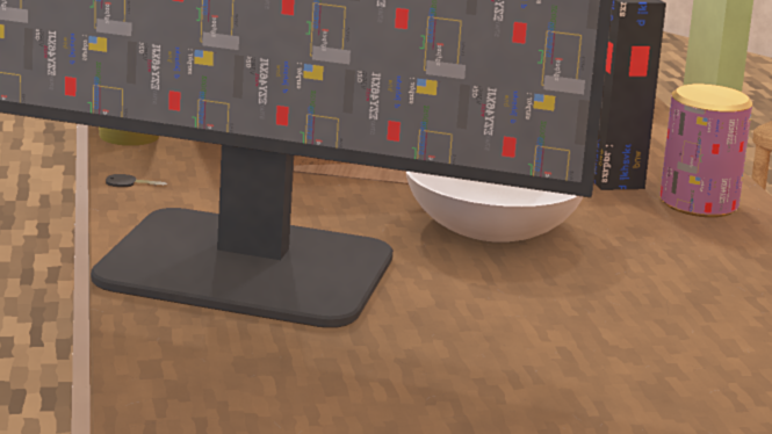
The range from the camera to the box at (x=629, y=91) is 150 cm.
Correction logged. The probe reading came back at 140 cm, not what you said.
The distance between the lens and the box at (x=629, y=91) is 140 cm.
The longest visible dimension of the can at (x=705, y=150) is 12 cm.
